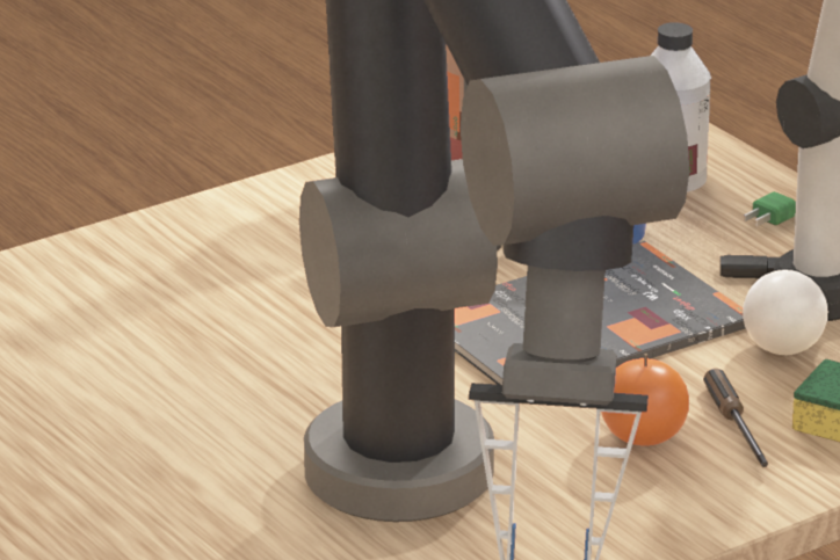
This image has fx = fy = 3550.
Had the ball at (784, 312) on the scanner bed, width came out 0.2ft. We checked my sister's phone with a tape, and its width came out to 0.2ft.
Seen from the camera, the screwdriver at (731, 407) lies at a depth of 8.4ft.
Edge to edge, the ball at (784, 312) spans 0.2ft.
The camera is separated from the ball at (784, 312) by 8.6ft.
